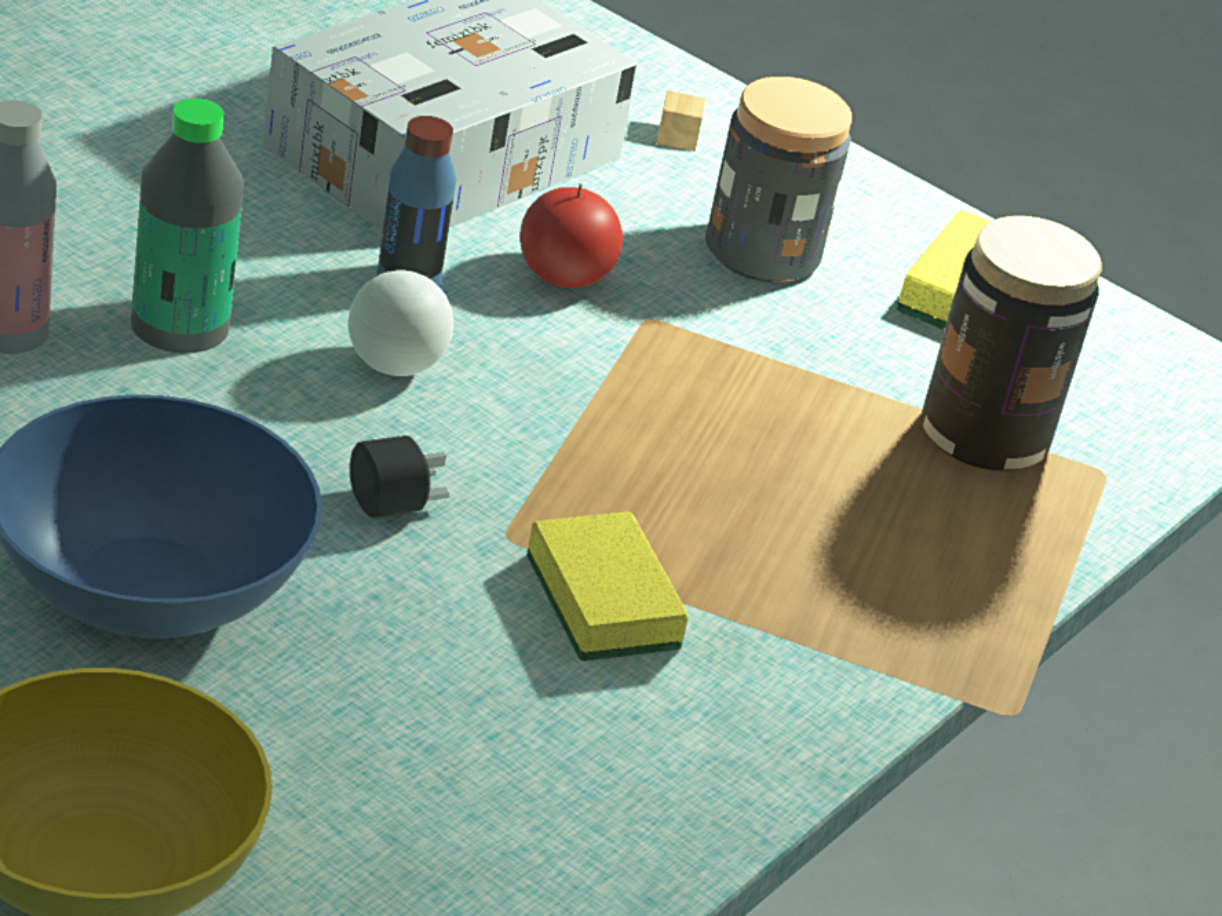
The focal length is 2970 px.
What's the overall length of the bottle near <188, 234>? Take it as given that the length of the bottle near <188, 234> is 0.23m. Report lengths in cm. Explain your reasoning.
Physical size ≈ 23.0 cm (your figure)
So the length is 23.0 cm.
